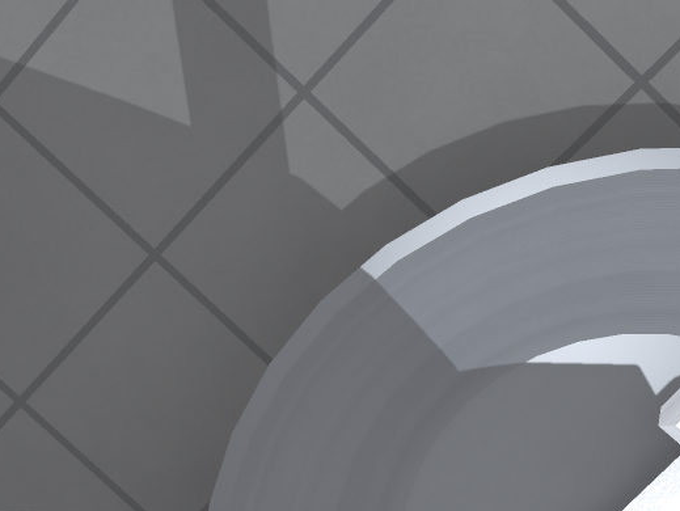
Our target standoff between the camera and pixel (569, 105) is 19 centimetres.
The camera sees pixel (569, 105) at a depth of 14 centimetres.
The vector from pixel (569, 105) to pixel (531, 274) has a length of 3 centimetres.
